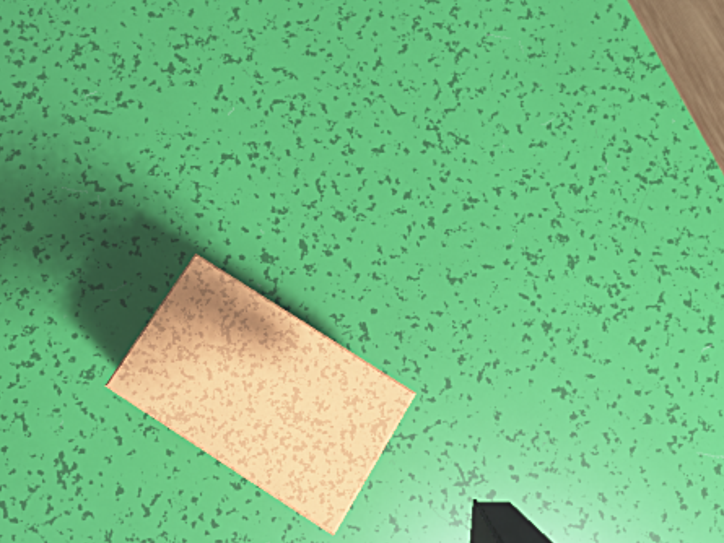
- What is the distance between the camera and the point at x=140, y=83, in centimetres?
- 26.1 cm
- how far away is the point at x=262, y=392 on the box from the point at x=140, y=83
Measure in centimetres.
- 14.7 cm
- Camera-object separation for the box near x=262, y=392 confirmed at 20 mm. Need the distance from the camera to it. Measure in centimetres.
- 20 mm can't be right. It looks like about 19.5 cm.
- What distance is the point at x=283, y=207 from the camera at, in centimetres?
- 26 cm
